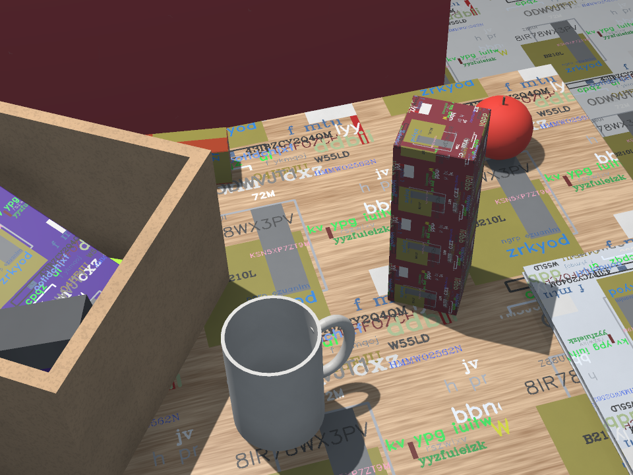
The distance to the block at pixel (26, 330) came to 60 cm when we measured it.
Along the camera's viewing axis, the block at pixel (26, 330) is 60 cm out.
